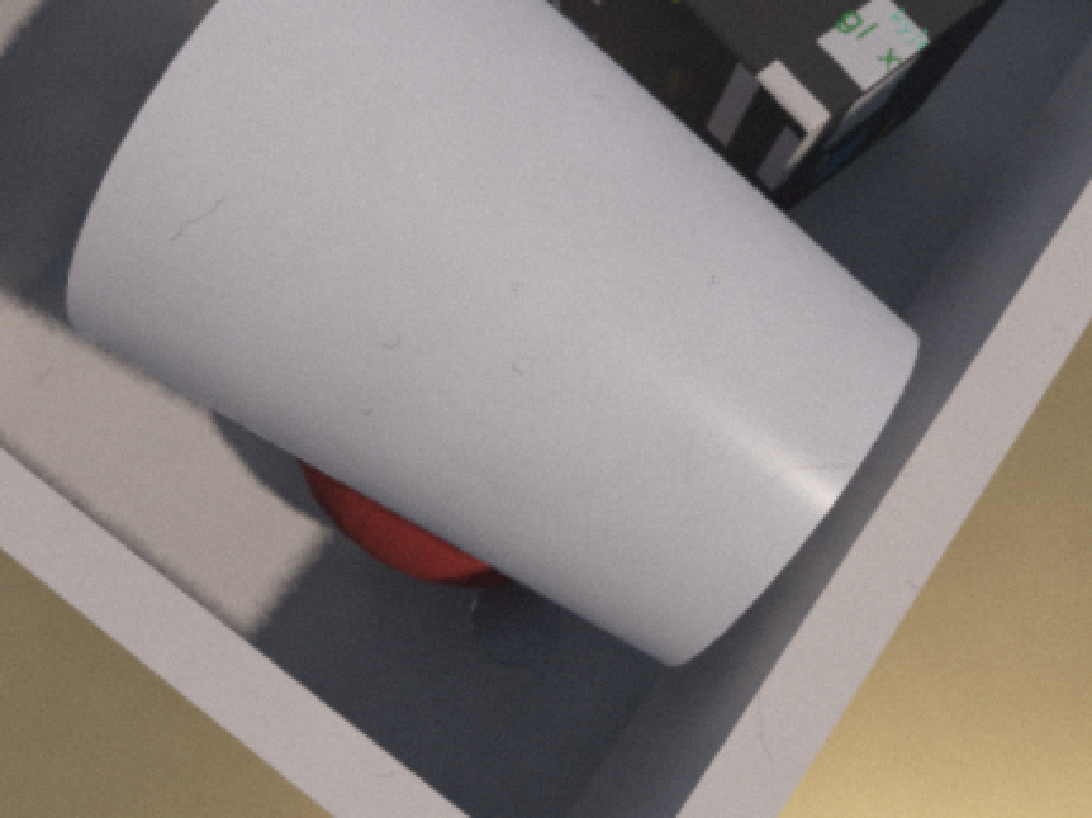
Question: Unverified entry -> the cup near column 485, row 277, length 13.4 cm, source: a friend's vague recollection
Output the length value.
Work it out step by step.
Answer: Depth ≈ 19.2 cm
Endpoints: (177, 55), (811, 530)
Apparent size = sqrt((811 - 177)^2 + (530 - 55)^2) = 792 px
Focal length ≈ 1440 px
Real size = depth * apparent size / focal length = 19.2 * 792 / 1440 = 10.6 cm
